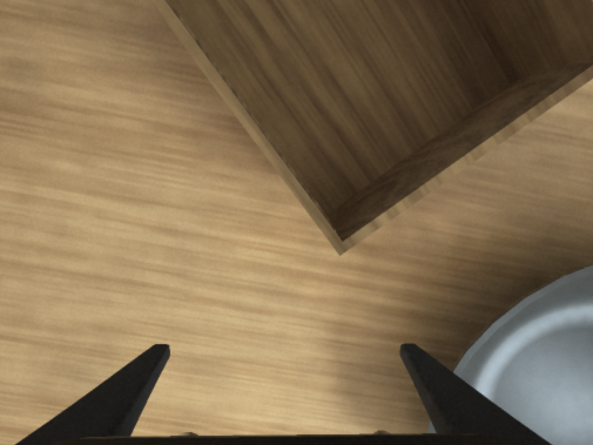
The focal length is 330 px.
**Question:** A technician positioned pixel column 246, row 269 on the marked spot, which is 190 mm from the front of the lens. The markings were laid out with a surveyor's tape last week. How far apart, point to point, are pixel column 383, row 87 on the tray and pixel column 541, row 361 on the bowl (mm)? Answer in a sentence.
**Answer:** The direct distance between pixel column 383, row 87 on the tray and pixel column 541, row 361 on the bowl works out to 190 mm.

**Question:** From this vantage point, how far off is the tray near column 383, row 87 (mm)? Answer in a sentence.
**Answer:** Relative to the camera, the tray near column 383, row 87 sits at a depth of 167 mm.

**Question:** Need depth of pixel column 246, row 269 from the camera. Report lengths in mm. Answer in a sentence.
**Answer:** The camera sees pixel column 246, row 269 at a depth of 190 mm.

